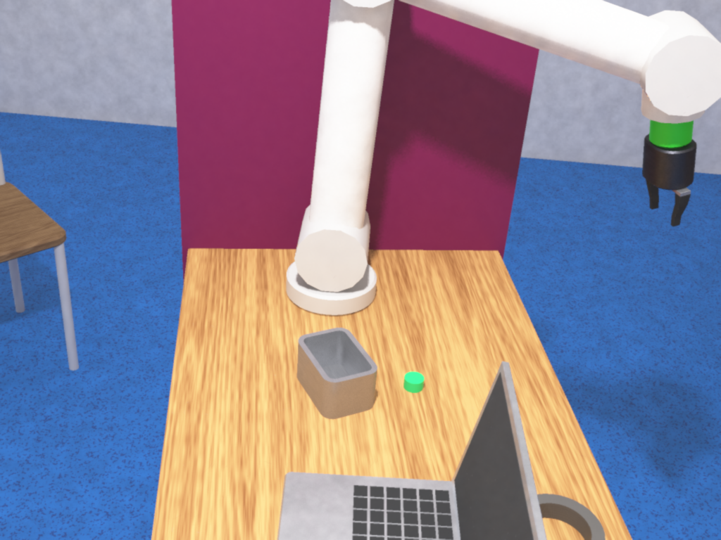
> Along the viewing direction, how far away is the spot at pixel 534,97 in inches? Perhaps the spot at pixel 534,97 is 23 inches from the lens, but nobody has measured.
161.9 inches
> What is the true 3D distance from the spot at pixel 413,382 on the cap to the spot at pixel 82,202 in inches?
105.9 inches
